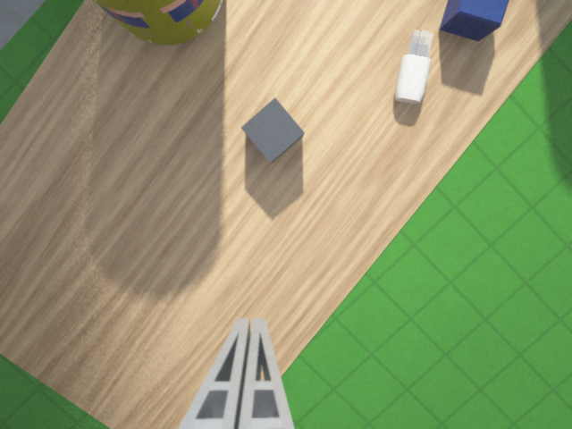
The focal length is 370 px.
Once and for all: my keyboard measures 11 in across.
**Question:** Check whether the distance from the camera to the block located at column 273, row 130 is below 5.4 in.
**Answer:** No

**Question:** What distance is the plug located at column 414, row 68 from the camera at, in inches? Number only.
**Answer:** 8.7

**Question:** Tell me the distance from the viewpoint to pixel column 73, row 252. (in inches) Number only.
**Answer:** 9.6

